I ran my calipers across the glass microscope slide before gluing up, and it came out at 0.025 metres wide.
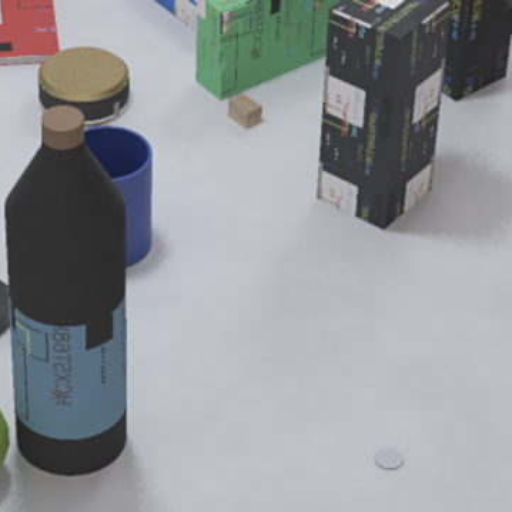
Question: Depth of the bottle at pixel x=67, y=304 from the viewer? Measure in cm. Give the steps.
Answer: True size ≈ 8.6 cm
Opposite edges: (9, 292), (126, 289)
Apparent size = sqrt((126 - 9)^2 + (292 - 289)^2) = 117 px
Focal length ≈ 2270 px
Depth = focal length * true size / apparent size = 2270 * 8.6 / 117 = 166.9 cm
